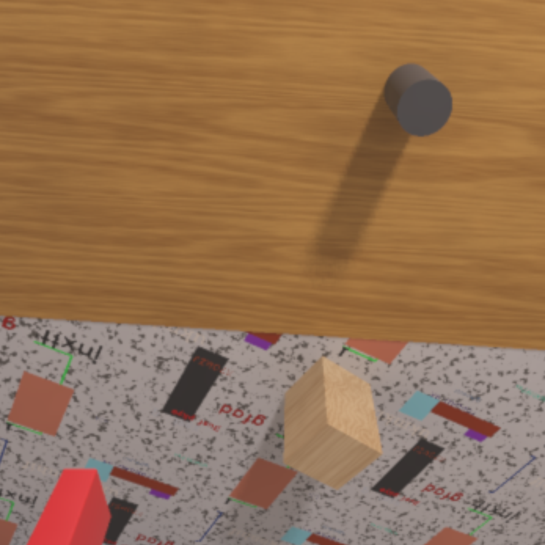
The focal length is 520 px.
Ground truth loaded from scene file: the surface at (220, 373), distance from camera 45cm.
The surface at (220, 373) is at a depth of 45cm.
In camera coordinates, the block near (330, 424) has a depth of 37cm.
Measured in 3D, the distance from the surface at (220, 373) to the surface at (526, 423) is 28cm.
